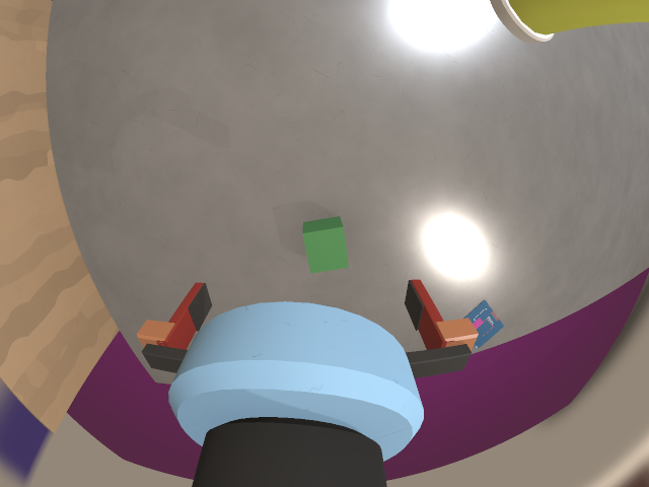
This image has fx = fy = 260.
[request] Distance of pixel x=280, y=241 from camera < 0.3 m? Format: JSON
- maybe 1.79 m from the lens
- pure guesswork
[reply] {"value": true}
